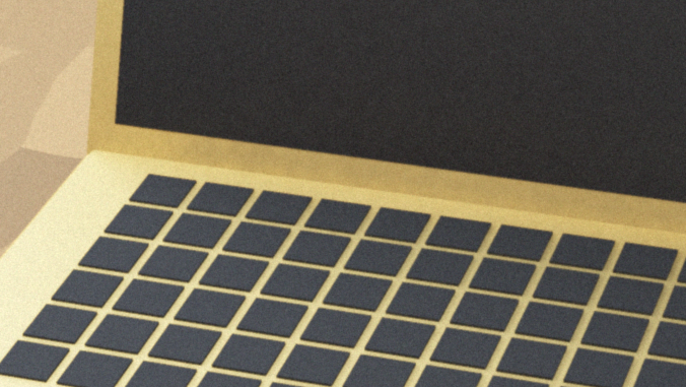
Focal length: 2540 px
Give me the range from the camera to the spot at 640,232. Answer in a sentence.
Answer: The camera is 75.5 centimeters from the spot at 640,232.
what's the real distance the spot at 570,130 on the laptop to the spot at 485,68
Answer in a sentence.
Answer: I get 3.2 centimeters.
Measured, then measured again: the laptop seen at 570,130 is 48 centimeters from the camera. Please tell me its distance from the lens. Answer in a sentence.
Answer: The camera is 48 centimeters from the laptop seen at 570,130.
